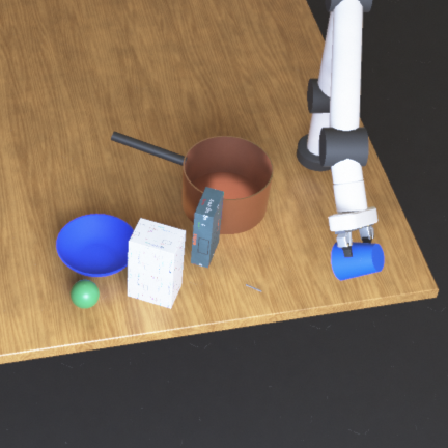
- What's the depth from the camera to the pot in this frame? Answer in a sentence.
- The scene depth at the pot is 9.1ft.
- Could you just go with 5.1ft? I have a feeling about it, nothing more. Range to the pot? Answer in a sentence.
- Along the camera's viewing axis, the pot is 9.1ft out.
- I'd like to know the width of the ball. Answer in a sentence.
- For the ball, the width is 0.2ft.
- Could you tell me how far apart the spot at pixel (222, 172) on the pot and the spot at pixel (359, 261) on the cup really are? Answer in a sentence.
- From the spot at pixel (222, 172) on the pot to the spot at pixel (359, 261) on the cup it is 1.7ft.
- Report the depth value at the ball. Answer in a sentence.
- The distance between the lens and the ball is 8ft.
